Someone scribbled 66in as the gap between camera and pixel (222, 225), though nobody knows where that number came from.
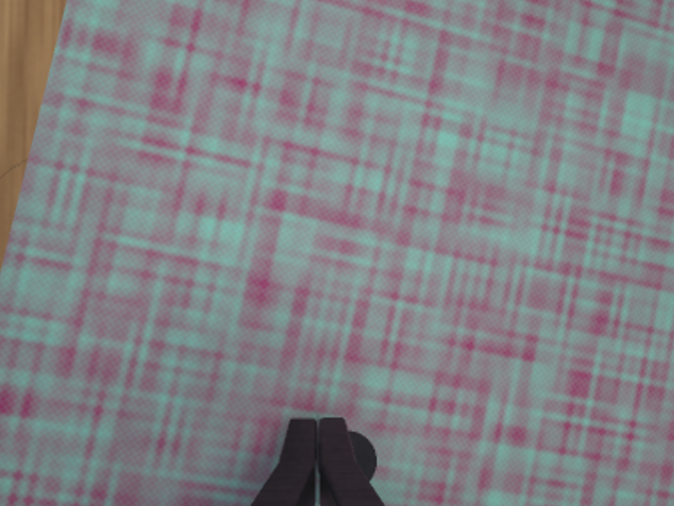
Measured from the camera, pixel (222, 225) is 6.1in away.
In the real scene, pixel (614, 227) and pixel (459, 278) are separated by 2.8in, point to point.
